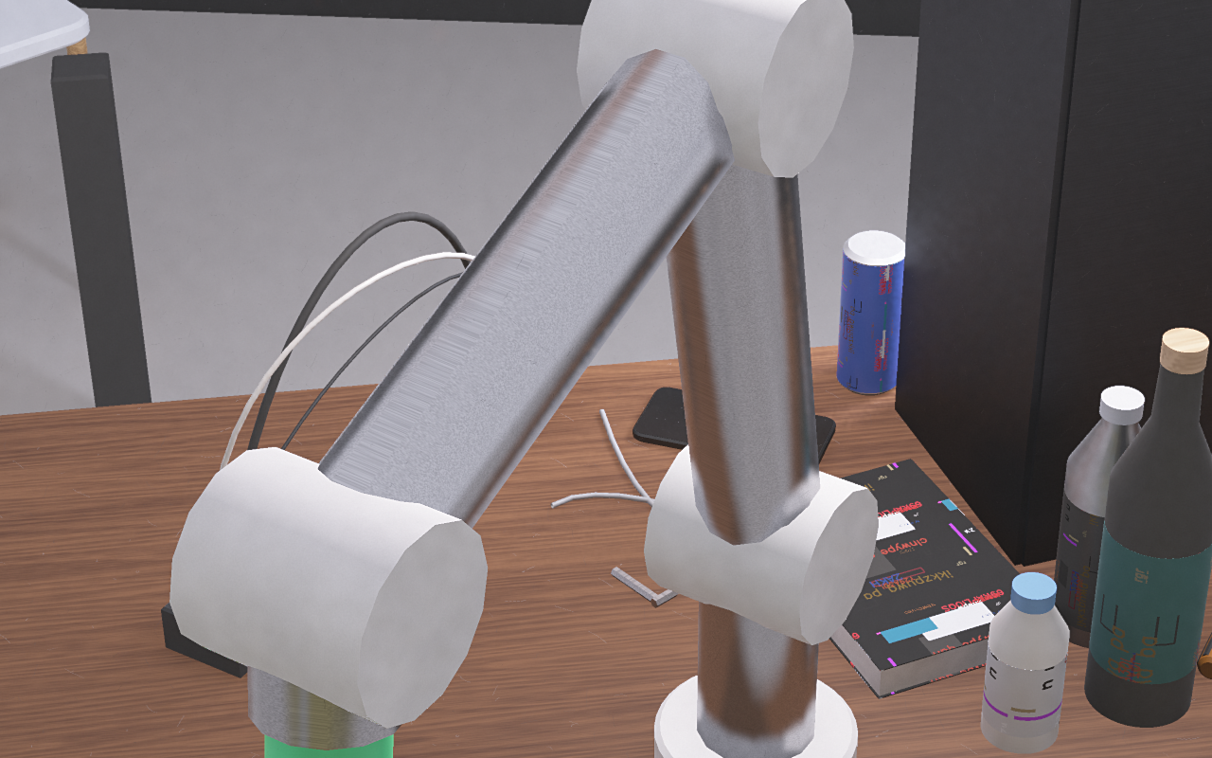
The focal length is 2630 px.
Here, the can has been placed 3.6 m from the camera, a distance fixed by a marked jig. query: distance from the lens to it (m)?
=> 3.6 m
